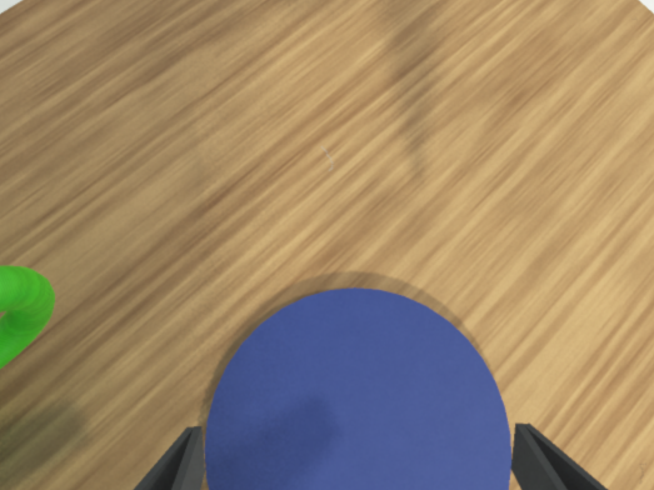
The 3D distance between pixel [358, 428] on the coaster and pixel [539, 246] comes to 91 millimeters.
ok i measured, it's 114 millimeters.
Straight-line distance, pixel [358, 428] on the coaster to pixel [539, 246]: 114 millimeters.
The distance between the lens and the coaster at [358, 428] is 217 millimeters.
